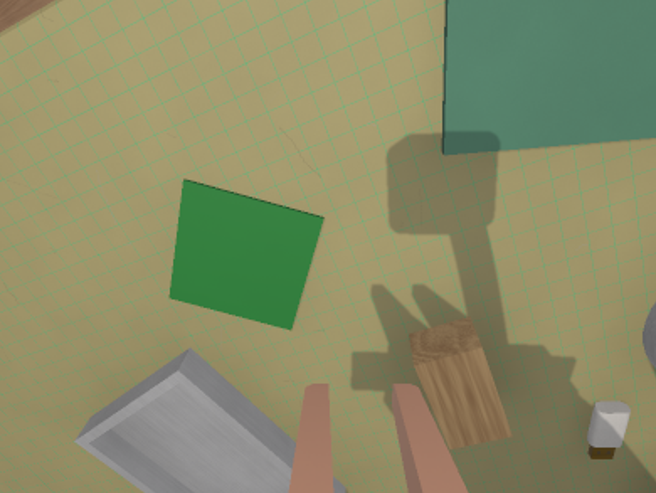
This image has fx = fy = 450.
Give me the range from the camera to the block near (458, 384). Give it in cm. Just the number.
22.3
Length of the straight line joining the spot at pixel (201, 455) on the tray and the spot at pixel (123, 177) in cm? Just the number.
19.1
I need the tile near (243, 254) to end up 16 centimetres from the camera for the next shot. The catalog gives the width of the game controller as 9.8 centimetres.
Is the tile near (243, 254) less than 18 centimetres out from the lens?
no
